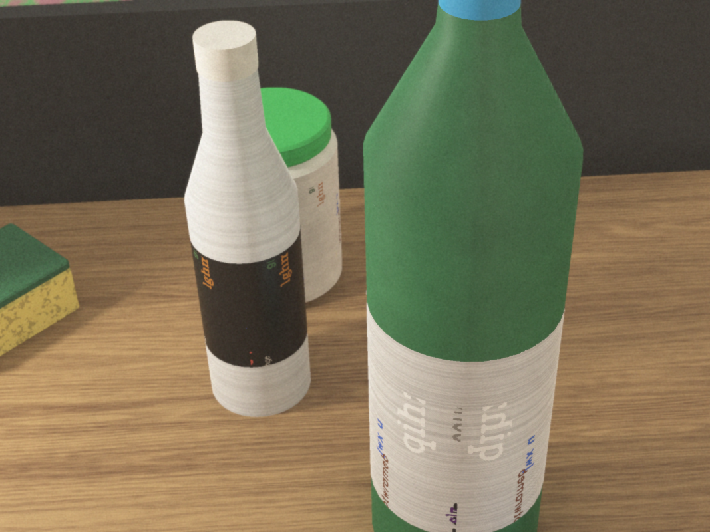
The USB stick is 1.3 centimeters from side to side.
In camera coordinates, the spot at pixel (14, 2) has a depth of 289.4 centimeters.
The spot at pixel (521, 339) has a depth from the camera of 46 centimeters.
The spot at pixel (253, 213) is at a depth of 56.6 centimeters.
